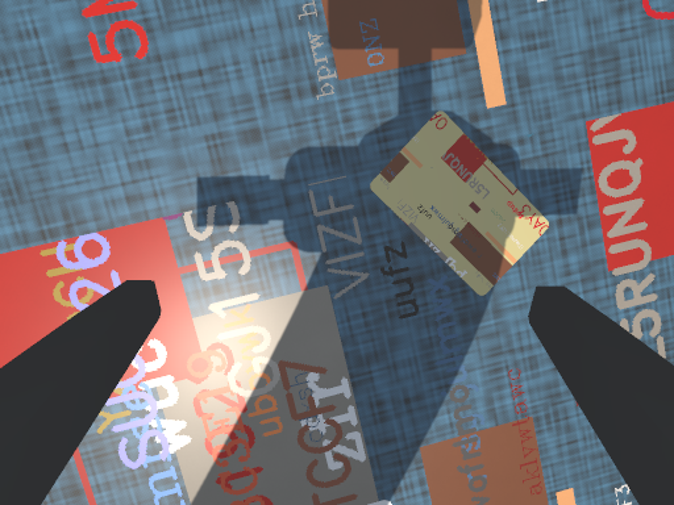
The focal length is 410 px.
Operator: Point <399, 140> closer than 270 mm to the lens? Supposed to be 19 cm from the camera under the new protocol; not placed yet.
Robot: yes
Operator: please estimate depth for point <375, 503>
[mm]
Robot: roughly 227 mm
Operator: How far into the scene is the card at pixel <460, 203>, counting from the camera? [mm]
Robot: roughly 214 mm
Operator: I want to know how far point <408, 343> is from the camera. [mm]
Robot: roughly 220 mm
